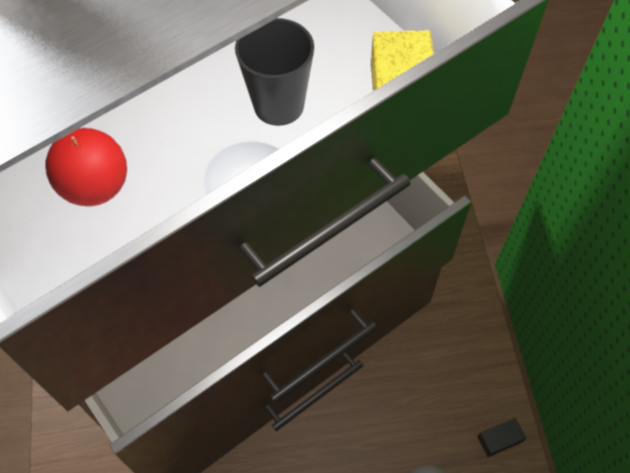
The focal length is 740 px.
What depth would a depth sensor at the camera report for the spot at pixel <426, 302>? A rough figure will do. 112 cm.
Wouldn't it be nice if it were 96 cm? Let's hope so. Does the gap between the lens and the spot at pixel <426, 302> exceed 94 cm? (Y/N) Y.
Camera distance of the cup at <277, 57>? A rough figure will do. 71 cm.
